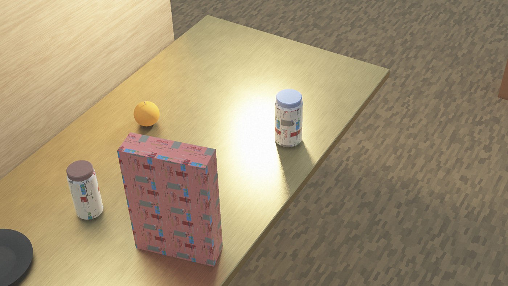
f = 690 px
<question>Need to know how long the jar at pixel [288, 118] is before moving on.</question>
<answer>0.5 ft</answer>
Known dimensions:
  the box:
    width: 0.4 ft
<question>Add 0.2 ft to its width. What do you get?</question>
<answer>0.6 ft</answer>
